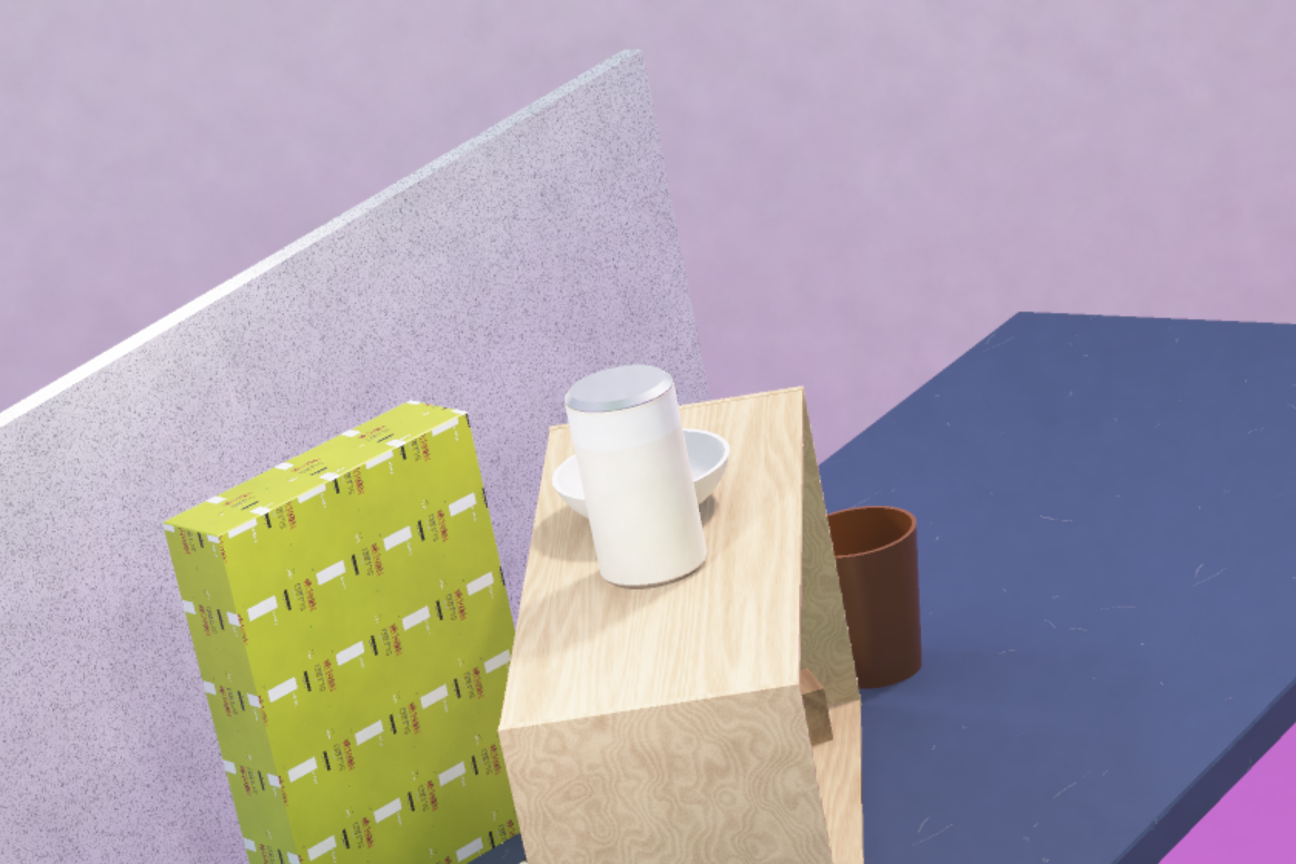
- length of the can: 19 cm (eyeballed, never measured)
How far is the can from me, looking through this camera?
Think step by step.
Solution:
Real size ≈ 13.4 cm
Edge pixels: (614, 367), (658, 587)
Apparent size = √((658 − 614)² + (587 − 367)²) = 224 px
Focal length ≈ 4110 px
Distance from the camera = focal length × real size / apparent size = 4110 × 13.4 / 224 = 245.9 cm
